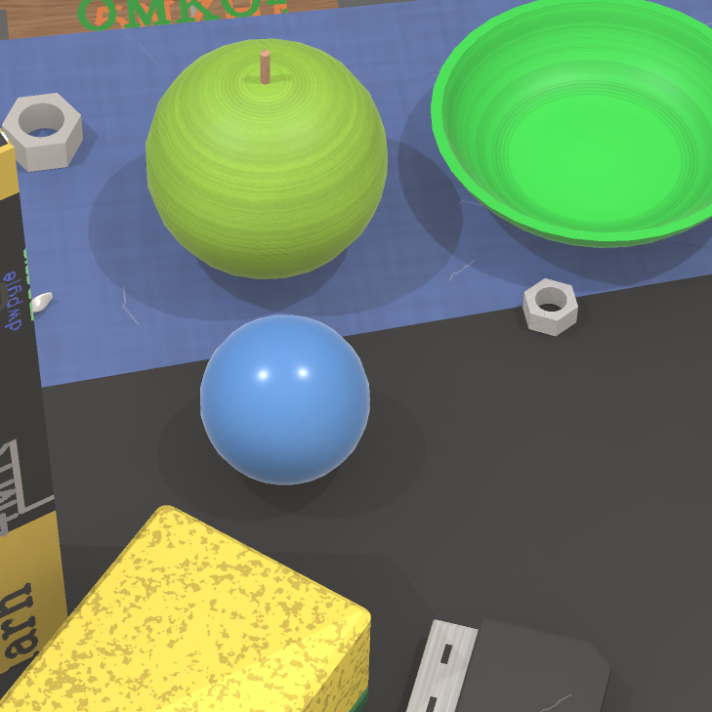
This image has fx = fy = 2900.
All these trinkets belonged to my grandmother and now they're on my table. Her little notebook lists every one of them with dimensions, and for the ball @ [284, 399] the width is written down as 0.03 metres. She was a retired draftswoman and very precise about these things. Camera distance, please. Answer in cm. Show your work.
Physical span = 3.0 cm, as given
Opposite edges: (225, 459), (344, 340)
Span in pixels = √((344 − 225)² + (459 − 340)²) = 168 px
Distance = focal length × physical span ÷ span in pixels = 2900 × 3.0 ÷ 168 = 51.8 cm
